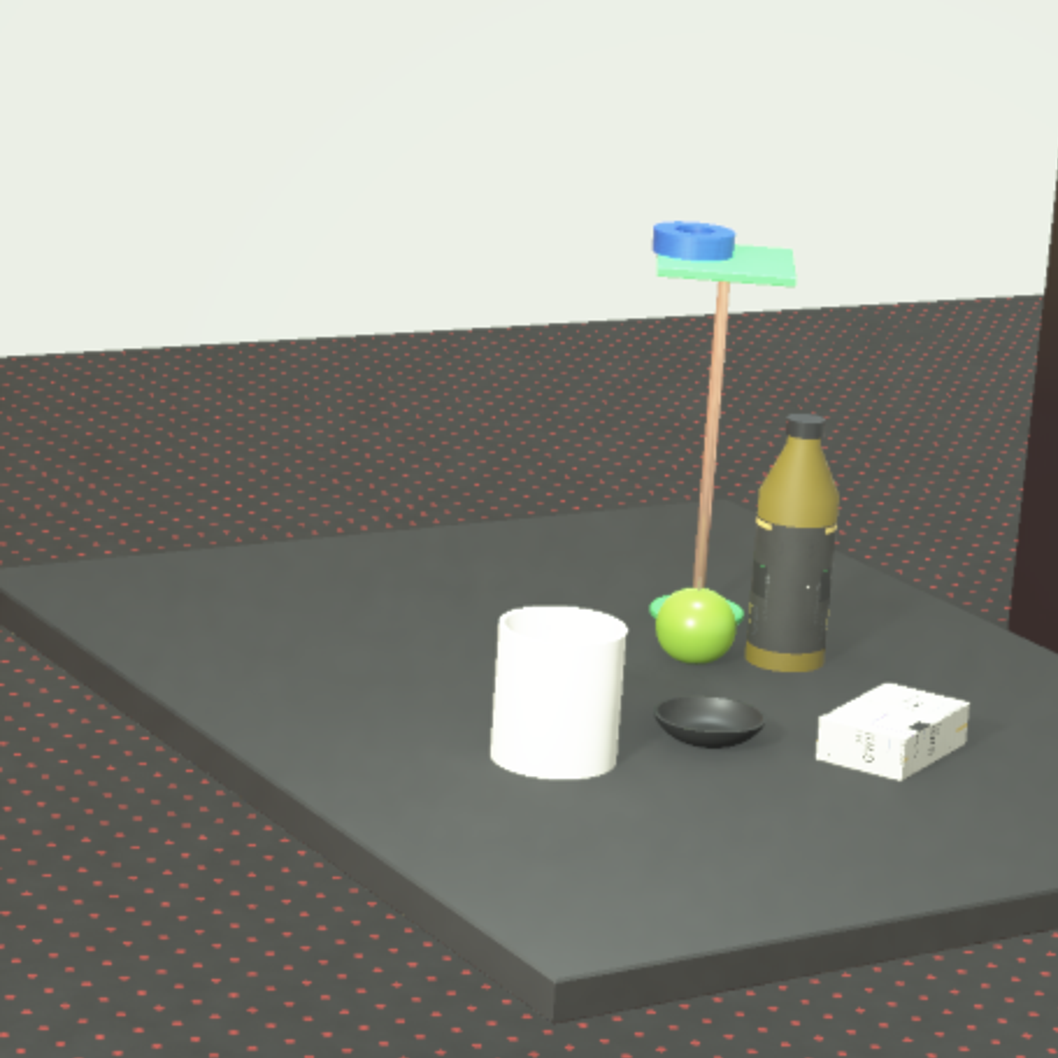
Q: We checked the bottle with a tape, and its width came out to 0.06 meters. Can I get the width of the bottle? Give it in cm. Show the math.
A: Physical span ≈ 6.0 cm, as given
So the width is 6.0 cm.
